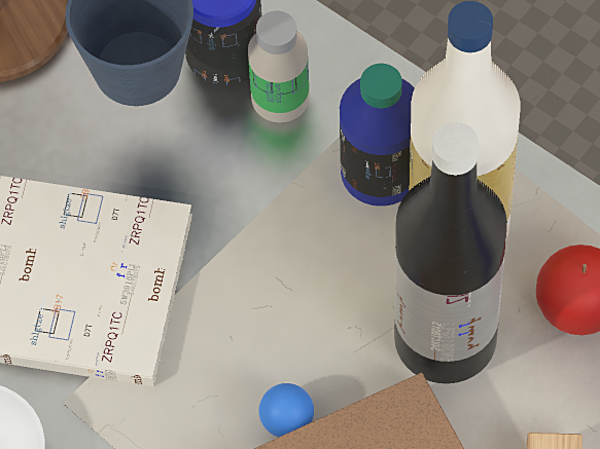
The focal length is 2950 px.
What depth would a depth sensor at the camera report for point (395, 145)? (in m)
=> 2.14
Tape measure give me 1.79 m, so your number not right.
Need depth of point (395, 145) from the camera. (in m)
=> 1.79
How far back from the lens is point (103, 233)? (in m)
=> 1.84
